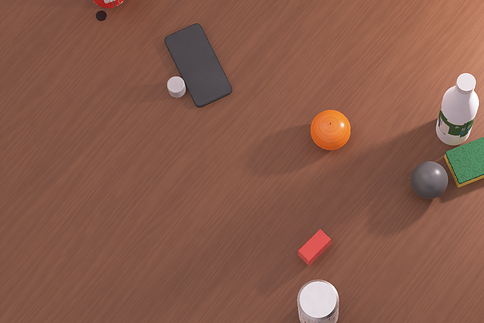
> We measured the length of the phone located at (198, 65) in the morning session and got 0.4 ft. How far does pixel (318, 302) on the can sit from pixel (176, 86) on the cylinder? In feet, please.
About 1.3 ft.
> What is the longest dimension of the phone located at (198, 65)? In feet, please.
0.4 ft.
